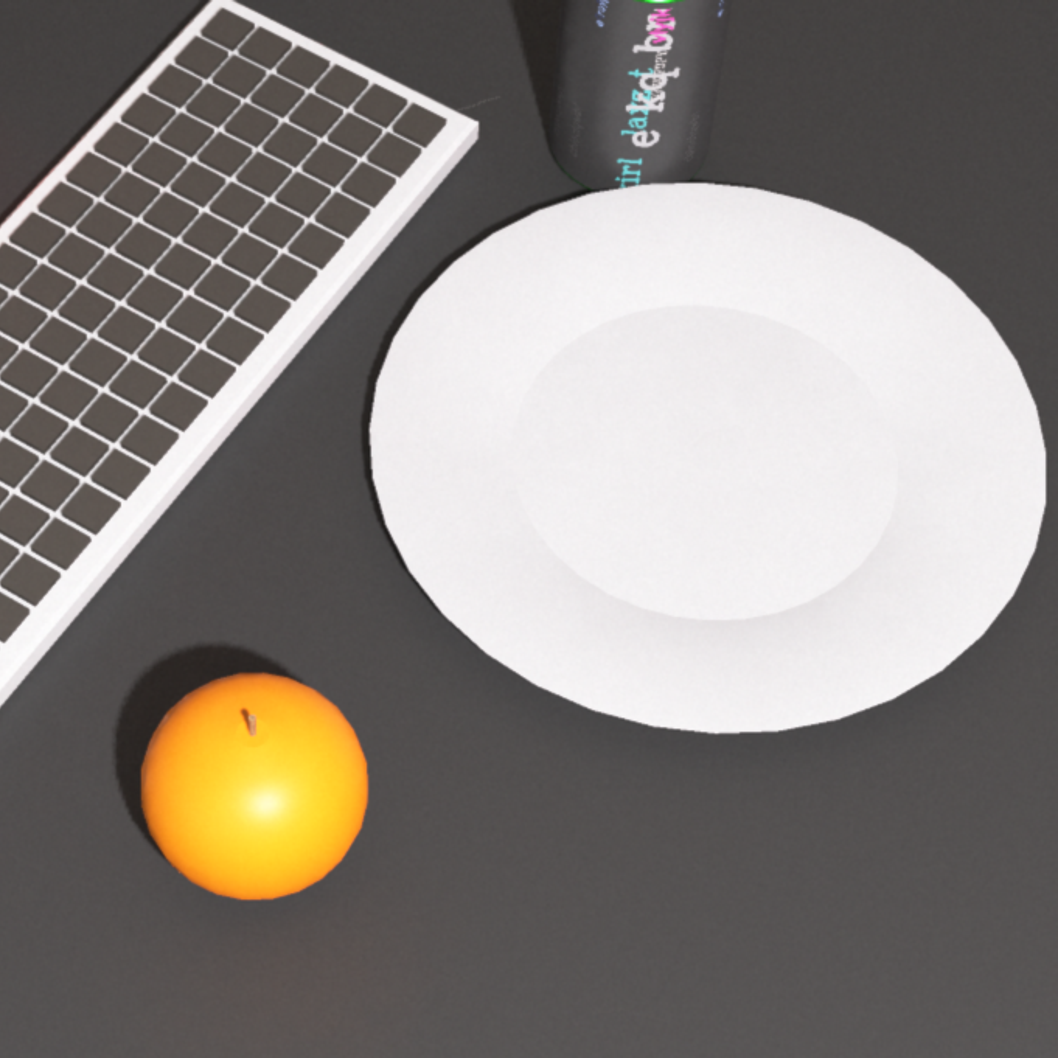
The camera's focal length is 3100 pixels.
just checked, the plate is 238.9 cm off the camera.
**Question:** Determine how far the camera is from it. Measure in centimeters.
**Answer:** 238.9 cm

